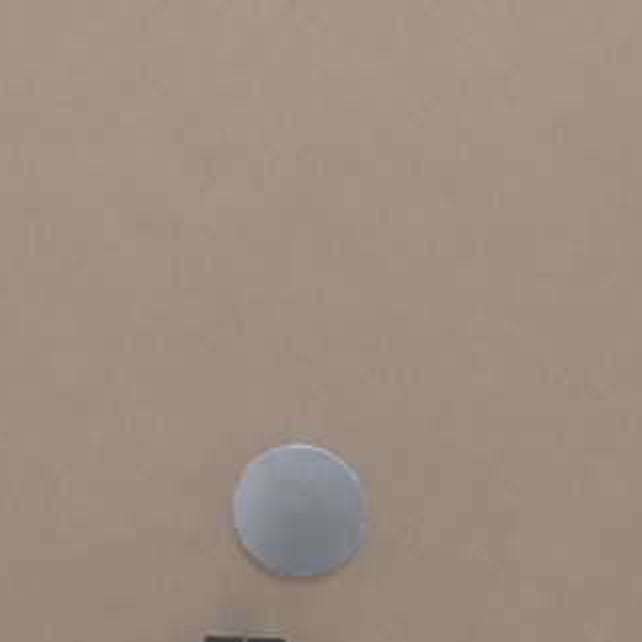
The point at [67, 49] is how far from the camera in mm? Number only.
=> 150
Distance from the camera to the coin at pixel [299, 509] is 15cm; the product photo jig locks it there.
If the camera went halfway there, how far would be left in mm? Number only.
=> 75
